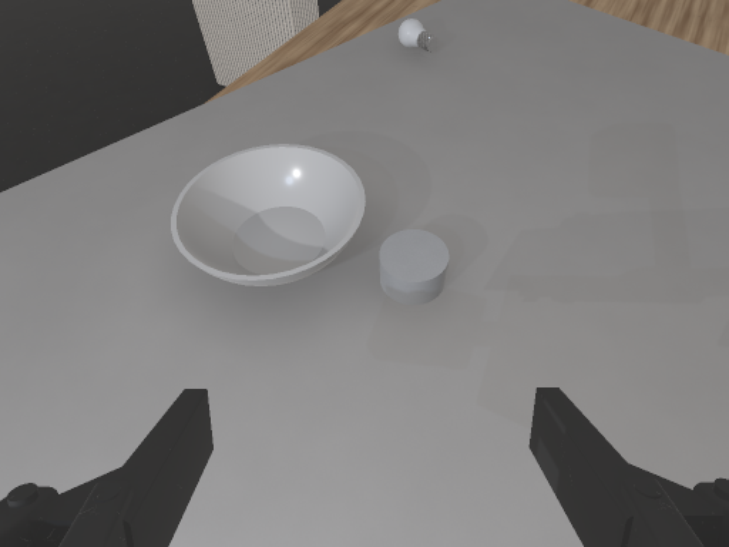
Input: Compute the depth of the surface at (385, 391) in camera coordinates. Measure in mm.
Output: about 223 mm
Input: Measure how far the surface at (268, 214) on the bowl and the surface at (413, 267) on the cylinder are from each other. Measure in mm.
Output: about 108 mm
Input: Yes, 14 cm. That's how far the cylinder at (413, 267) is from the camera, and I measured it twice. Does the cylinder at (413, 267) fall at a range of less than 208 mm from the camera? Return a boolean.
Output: true
